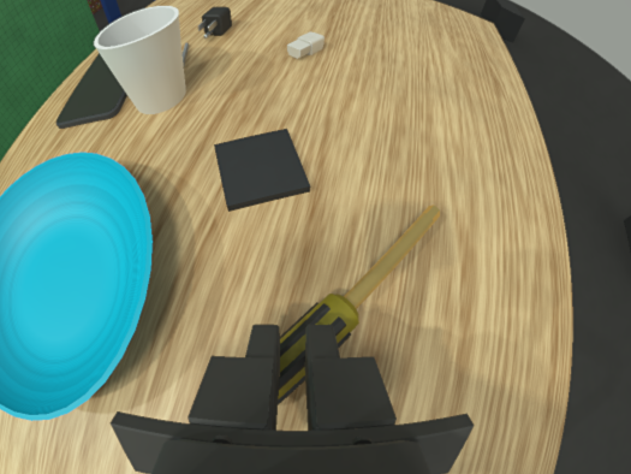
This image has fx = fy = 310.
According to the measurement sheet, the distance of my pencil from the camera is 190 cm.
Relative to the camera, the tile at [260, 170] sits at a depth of 19 cm.
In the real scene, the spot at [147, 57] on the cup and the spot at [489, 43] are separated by 44 cm, point to point.
